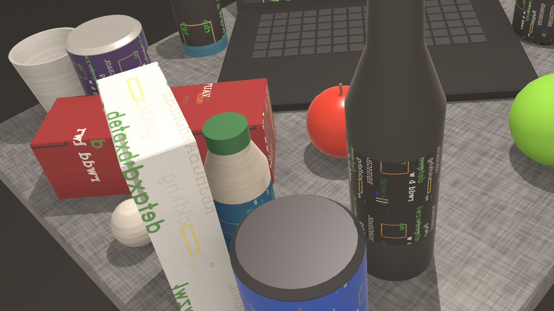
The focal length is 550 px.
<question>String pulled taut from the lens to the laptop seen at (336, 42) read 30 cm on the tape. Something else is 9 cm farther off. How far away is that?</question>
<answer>39 cm</answer>
